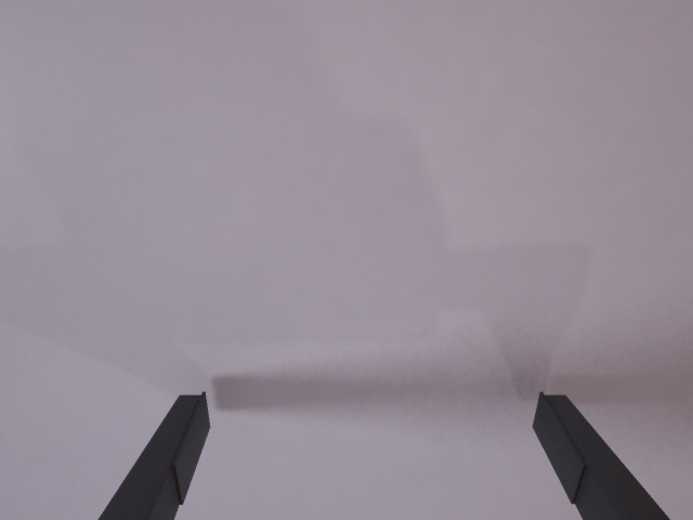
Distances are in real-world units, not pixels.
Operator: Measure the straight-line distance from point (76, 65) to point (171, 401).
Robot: Roughly 10.3 centimeters.
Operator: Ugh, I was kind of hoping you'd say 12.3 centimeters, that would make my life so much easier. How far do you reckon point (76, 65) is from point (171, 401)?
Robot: Roughly 10.3 centimeters.
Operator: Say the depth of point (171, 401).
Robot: Roughly 15.5 centimeters.
